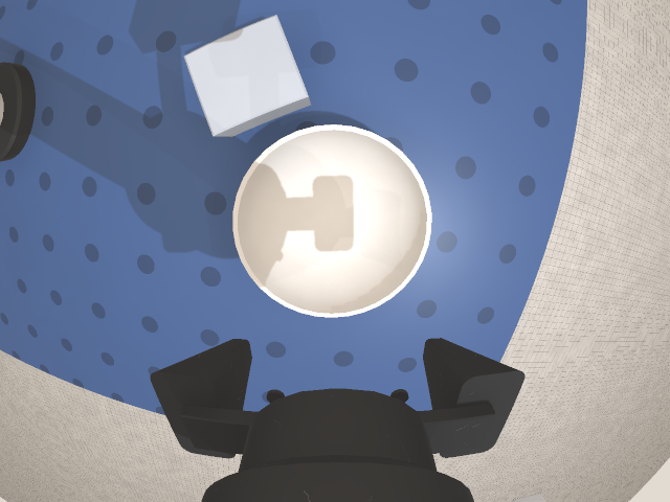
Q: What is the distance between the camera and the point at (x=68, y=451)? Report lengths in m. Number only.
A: 1.238
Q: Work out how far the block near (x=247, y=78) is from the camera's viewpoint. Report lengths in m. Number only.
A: 0.152
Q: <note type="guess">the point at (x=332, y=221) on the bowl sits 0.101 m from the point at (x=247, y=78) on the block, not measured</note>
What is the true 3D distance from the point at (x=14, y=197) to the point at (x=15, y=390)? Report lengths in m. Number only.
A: 1.892
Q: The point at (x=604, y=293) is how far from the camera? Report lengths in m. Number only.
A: 0.997
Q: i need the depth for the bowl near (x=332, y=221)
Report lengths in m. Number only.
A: 0.218
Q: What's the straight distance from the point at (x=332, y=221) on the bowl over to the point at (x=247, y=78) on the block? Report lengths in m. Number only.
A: 0.105
